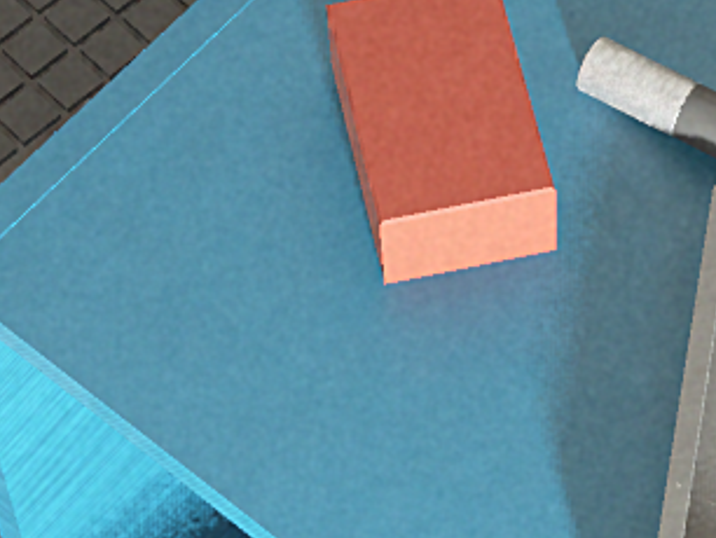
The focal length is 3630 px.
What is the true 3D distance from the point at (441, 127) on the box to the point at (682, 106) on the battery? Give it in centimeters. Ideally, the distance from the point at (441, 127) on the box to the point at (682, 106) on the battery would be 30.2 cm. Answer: 6
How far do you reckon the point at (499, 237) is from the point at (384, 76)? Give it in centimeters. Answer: 4.7
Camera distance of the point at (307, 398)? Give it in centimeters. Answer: 84
